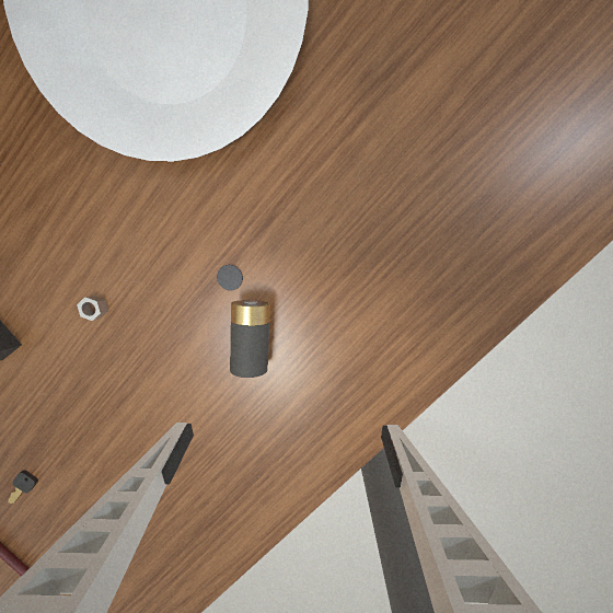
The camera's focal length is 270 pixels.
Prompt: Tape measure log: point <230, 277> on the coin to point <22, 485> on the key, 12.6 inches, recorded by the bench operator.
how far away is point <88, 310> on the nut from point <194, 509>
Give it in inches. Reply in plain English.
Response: Straight line: 9.1 inches.

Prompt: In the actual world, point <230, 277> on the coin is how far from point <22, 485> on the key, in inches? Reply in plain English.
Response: It comes to 12.6 inches.

